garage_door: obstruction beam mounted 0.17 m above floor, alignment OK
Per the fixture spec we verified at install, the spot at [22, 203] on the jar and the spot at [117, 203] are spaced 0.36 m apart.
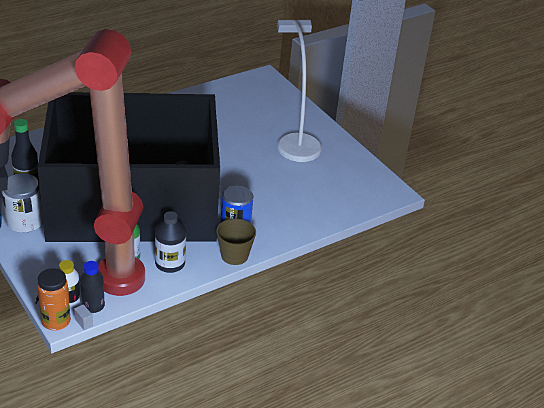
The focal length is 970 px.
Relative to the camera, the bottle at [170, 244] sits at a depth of 2.35 m.
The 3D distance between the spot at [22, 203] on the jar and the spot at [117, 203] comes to 0.36 m.
